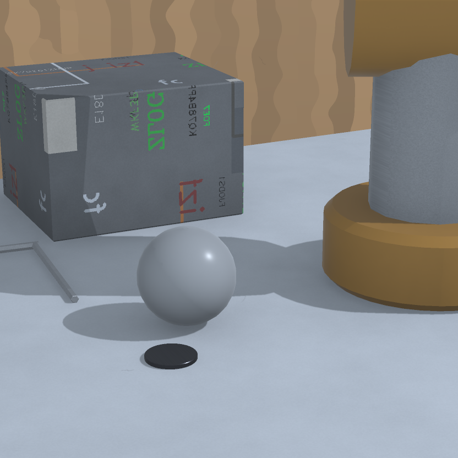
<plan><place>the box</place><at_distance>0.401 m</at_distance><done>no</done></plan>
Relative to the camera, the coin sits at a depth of 0.507 m.
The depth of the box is 0.644 m.
